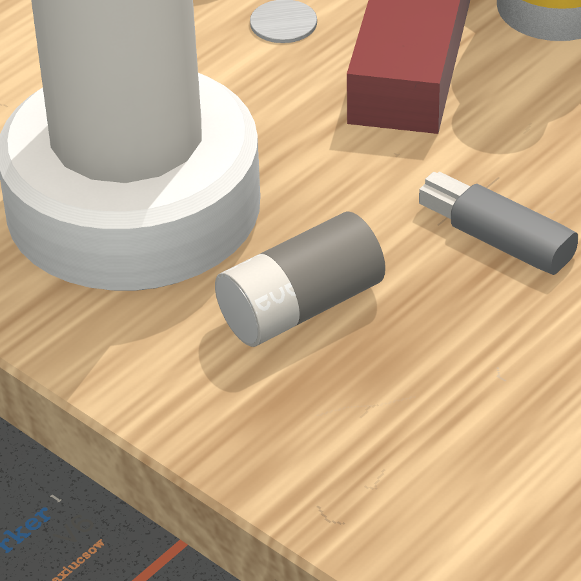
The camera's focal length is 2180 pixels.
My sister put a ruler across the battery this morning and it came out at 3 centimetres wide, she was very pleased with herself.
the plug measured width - 2 centimetres
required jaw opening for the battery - 3 centimetres
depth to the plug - 85.8 centimetres
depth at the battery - 81.6 centimetres
